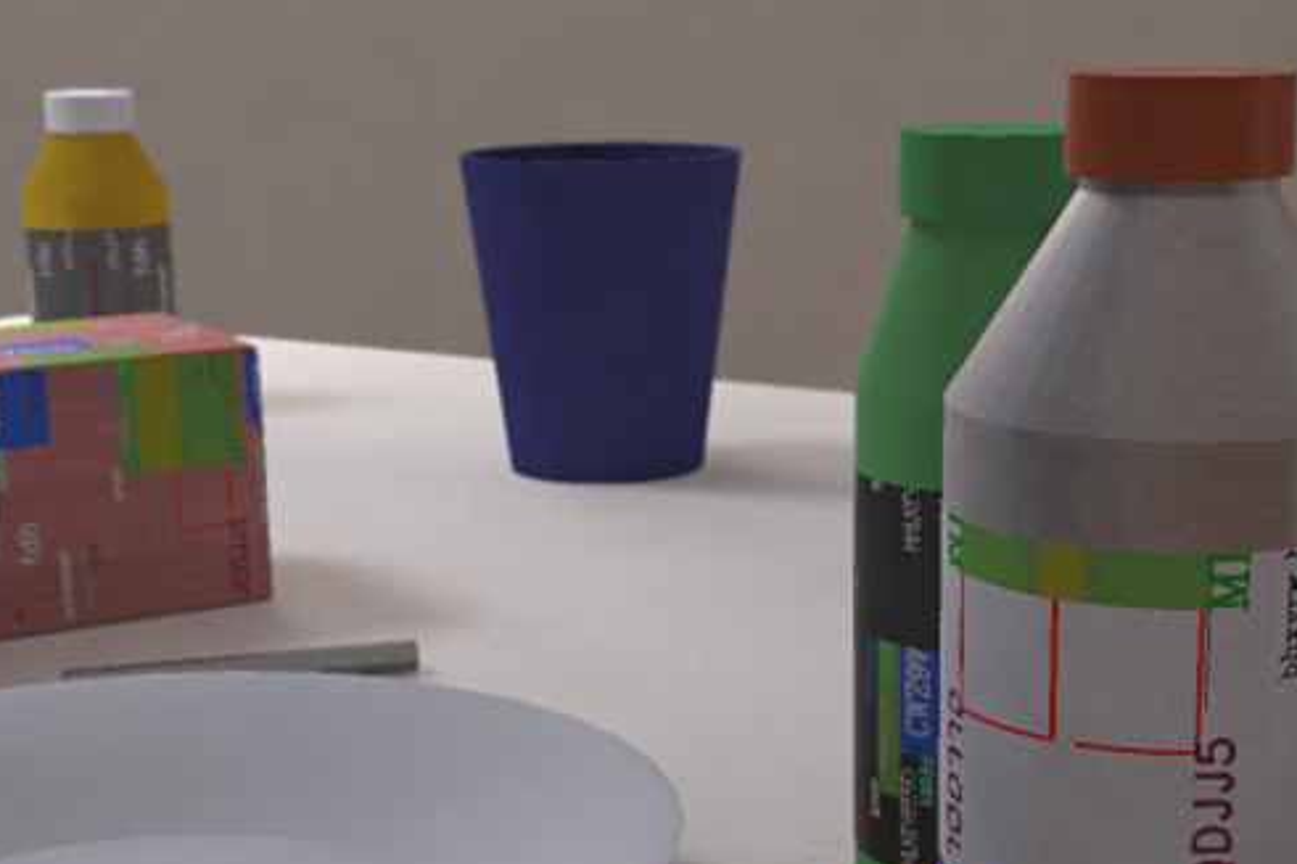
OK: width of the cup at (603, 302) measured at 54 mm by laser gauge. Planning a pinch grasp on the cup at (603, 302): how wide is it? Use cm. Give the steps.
Real size = 5.4 cm, as given
There's nothing to calculate: the width is 5.4 cm.
